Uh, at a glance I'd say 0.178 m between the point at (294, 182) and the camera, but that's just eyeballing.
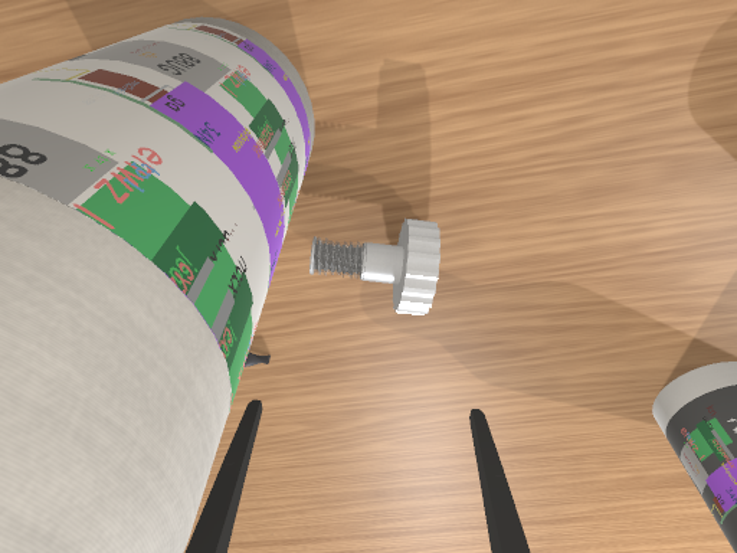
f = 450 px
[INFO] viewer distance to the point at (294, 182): 0.126 m
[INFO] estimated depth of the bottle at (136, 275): 0.054 m
